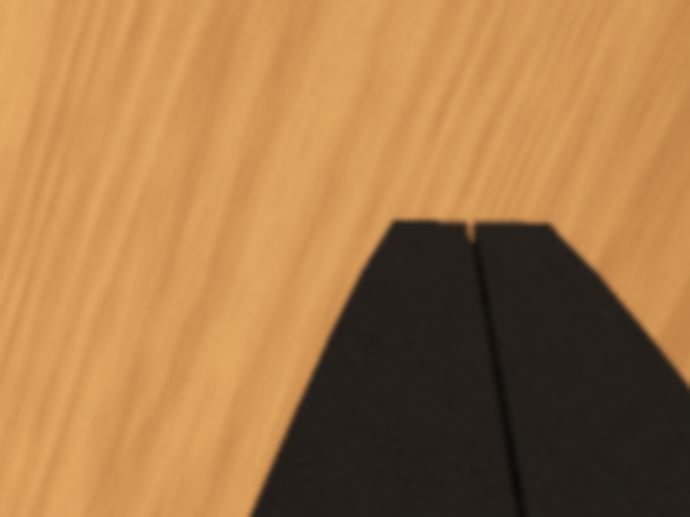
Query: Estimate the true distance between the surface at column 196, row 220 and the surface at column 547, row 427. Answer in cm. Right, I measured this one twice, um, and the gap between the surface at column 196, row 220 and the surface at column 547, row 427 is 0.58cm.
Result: It looks closer to 36.5cm, so I'd double-check that 0.58cm.
